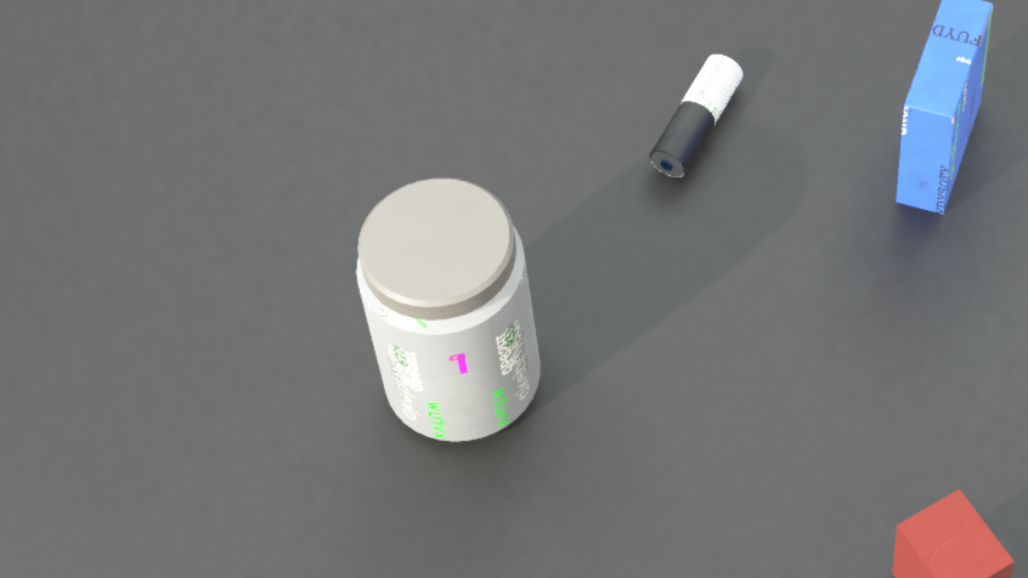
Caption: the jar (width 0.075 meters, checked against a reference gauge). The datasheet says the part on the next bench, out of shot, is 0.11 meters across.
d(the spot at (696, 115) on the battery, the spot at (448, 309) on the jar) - 0.239 meters.
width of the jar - 0.075 meters.
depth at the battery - 1.241 meters.
